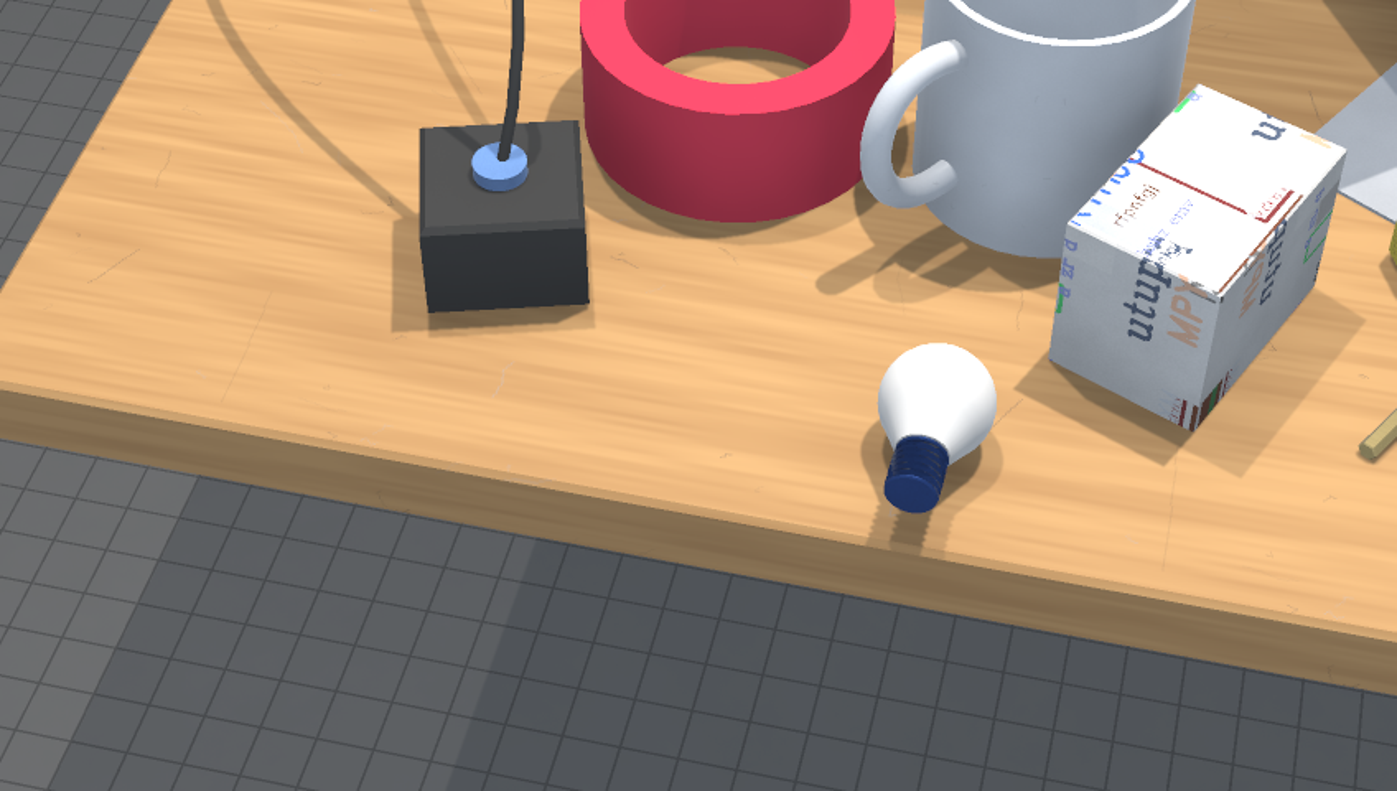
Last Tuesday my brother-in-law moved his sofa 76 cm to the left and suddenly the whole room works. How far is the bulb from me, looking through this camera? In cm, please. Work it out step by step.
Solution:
True size ≈ 3.1 cm
Edge pixels: (885, 428), (989, 428)
Size in pixels = 989 - 885 = 104 px
Focal length ≈ 2600 px
Distance = focal length * true size / size in pixels = 2600 * 3.1 / 104 = 77.5 cm
